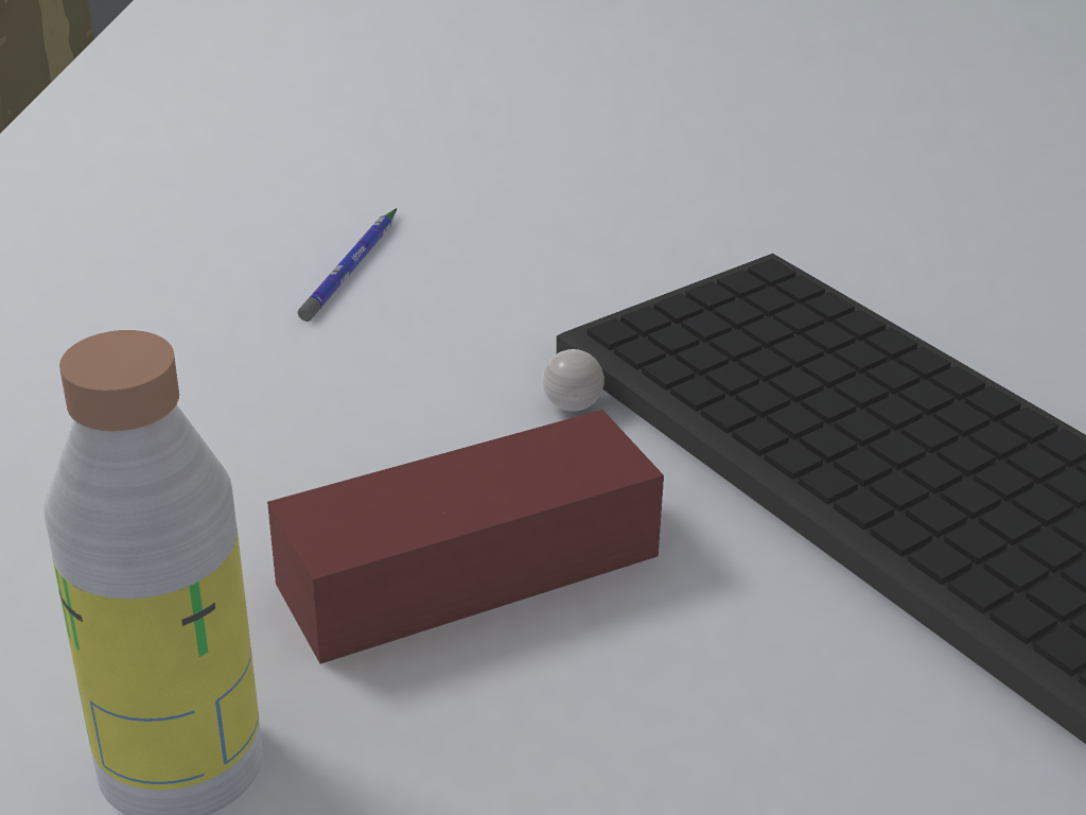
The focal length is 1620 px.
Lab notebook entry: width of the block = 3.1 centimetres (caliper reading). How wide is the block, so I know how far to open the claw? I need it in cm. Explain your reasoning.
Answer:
Physical size ≈ 3.1 cm (given)
Answer: 3.1 cm
